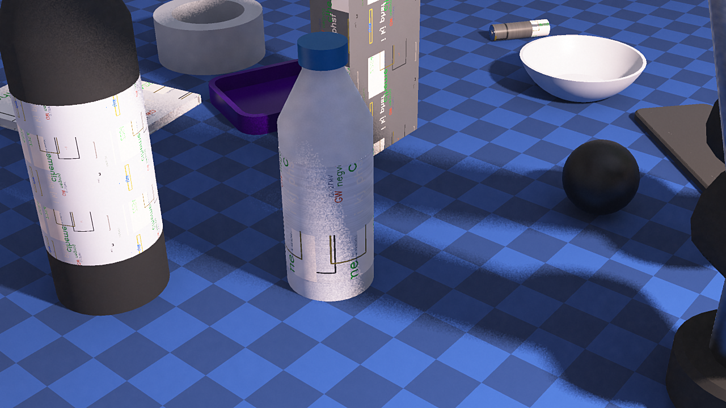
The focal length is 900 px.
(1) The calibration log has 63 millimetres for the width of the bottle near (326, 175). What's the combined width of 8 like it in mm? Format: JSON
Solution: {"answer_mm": 504}
